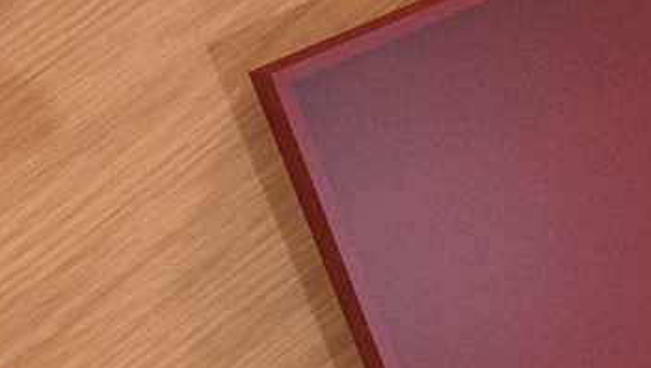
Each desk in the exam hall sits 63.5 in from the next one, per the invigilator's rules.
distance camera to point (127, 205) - 9.3 in
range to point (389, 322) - 9.9 in
